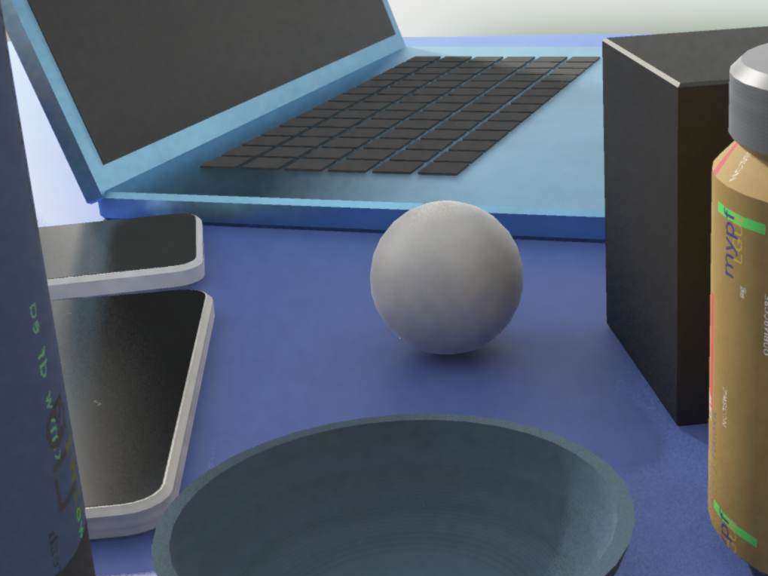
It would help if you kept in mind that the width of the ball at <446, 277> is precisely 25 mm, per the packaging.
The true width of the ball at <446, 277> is 25 mm.
